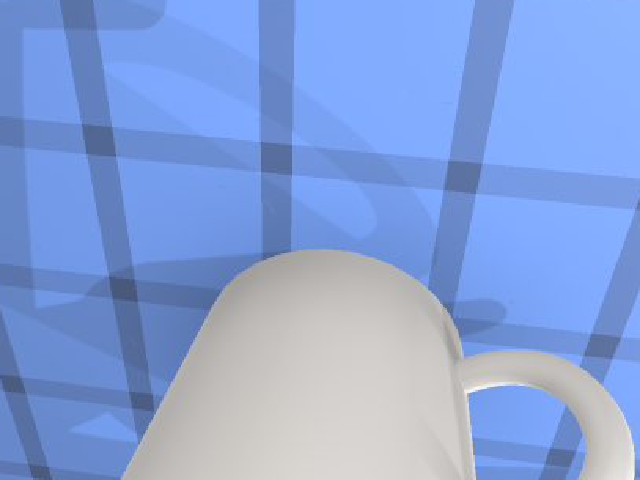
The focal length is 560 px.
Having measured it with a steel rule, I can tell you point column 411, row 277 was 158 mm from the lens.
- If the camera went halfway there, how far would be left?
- 79 mm
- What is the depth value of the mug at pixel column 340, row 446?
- 101 mm
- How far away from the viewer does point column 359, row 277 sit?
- 148 mm
